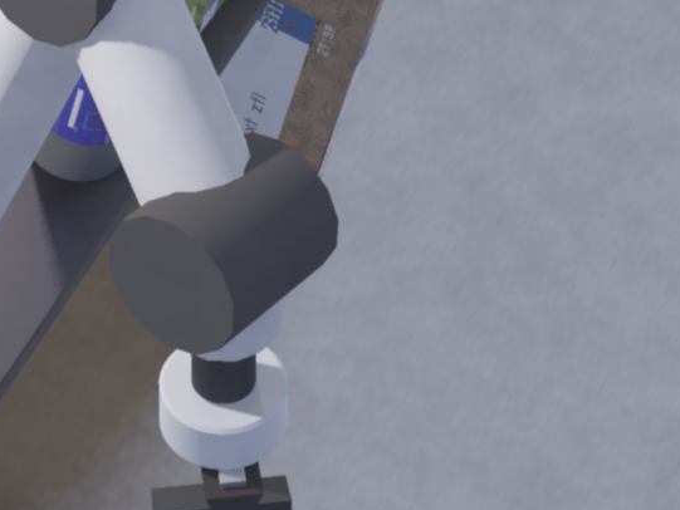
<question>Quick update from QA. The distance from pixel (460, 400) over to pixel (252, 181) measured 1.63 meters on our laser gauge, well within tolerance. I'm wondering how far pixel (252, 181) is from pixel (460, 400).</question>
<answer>1.63 meters</answer>
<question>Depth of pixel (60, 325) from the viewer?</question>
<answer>Approximately 4.72 meters</answer>
